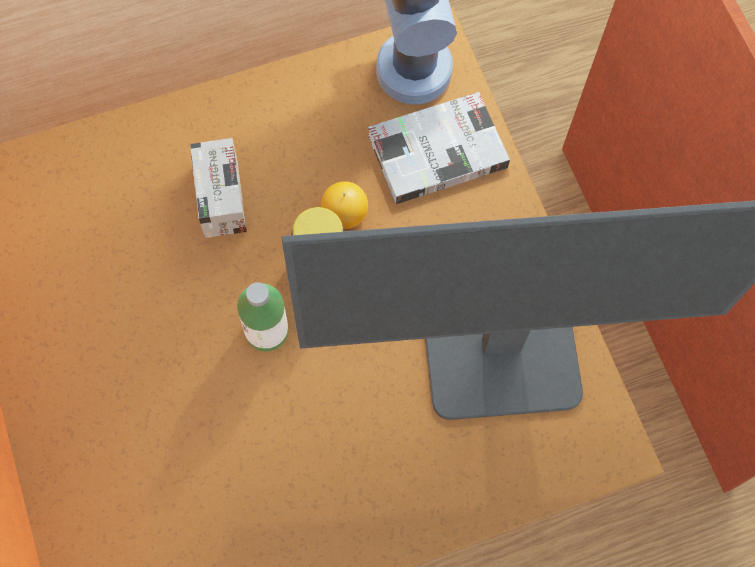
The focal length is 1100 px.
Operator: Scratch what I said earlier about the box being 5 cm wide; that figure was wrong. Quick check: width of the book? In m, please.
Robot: 0.14
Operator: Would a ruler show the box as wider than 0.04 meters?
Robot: yes
